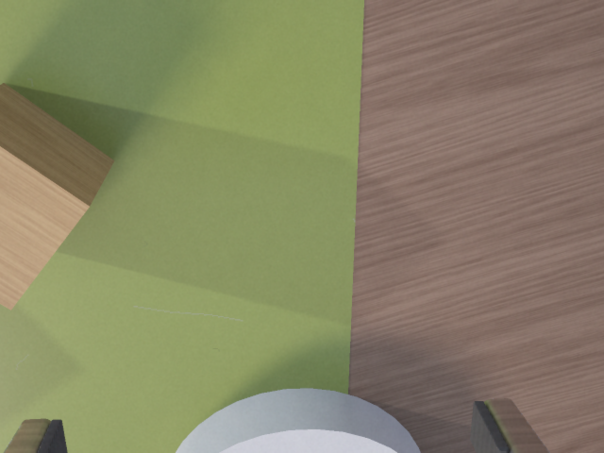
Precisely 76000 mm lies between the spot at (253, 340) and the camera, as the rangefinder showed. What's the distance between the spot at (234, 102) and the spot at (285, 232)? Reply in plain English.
Close to 50 mm.
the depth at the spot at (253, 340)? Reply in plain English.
About 251 mm, going by the photo. Is 76000 mm a typo?
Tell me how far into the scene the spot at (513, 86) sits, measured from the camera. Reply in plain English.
Around 222 mm.
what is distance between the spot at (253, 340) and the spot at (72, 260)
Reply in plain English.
73 mm or so.
